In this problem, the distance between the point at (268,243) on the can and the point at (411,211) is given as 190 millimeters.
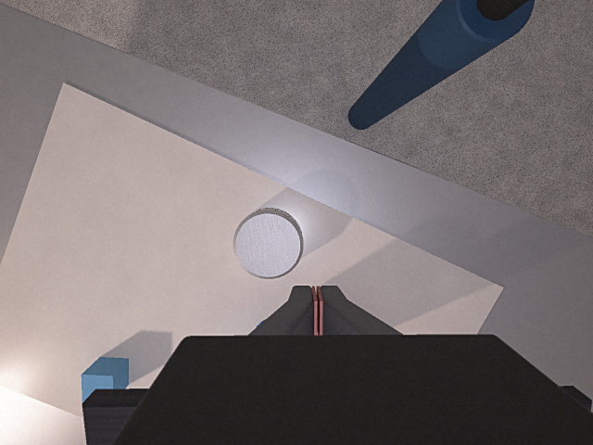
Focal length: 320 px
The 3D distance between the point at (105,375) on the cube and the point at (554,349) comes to 600 millimeters.
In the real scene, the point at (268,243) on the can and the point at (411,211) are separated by 190 millimeters, point to point.
